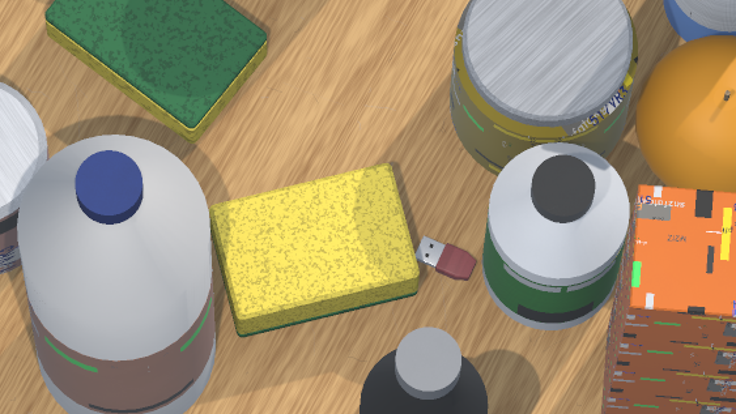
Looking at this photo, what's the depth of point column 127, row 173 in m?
Relative to the camera, point column 127, row 173 sits at a depth of 2.68 meters.
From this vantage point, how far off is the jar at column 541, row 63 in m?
The jar at column 541, row 63 has a depth from the camera of 2.9 meters.
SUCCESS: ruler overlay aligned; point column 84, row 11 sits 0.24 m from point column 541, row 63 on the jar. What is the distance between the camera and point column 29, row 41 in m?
The camera sees point column 29, row 41 at a depth of 2.99 meters.
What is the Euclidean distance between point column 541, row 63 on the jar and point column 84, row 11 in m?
In the real scene, point column 541, row 63 on the jar and point column 84, row 11 are separated by 0.24 meters, point to point.
